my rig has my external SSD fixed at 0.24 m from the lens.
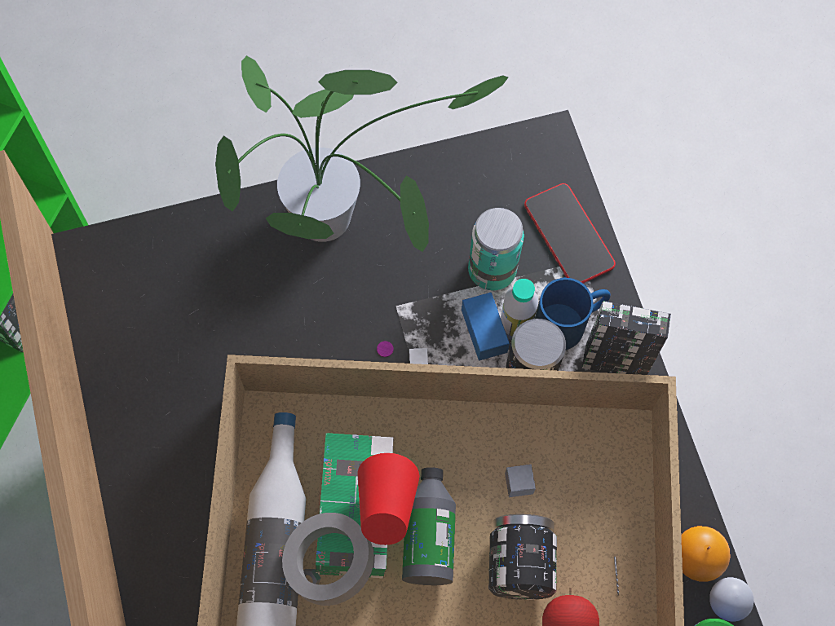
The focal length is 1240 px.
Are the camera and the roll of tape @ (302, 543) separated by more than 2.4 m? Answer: nope
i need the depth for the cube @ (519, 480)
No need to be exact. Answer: 1.7 m
